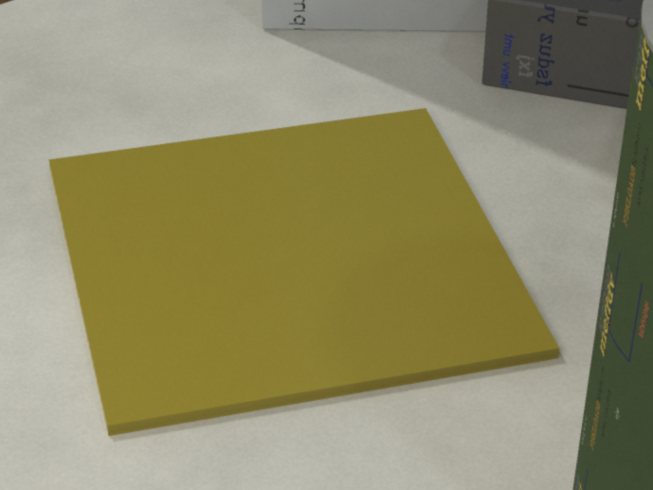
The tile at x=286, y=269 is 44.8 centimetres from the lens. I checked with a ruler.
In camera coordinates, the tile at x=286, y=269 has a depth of 44.8 centimetres.
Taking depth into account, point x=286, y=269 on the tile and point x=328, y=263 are 1.2 centimetres apart.
